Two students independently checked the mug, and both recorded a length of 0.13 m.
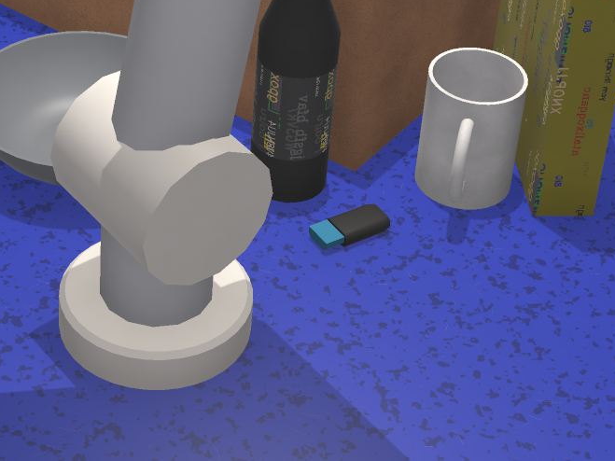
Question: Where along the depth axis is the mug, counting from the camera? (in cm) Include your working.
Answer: Real span = 13.0 cm (as stated)
Edge pixels: (459, 208), (482, 48)
Span in pixels = sqrt((482 - 459)**2 + (208 - 48)**2) = 162 px
Focal length ~ 1870 px
Depth = focal length * real span / span in pixels = 1870 * 13.0 / 162 = 150.1 cm
